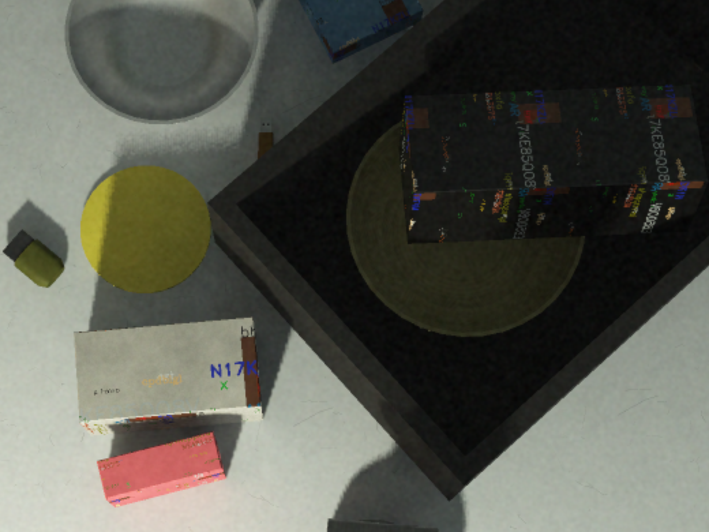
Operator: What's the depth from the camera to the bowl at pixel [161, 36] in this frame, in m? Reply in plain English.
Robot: Somewhere near 1.4 m.
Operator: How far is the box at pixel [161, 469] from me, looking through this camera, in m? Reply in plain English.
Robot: Close to 1.26 m.
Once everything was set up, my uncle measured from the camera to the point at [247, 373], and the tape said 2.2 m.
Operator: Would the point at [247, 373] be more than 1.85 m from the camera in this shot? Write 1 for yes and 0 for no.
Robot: 1
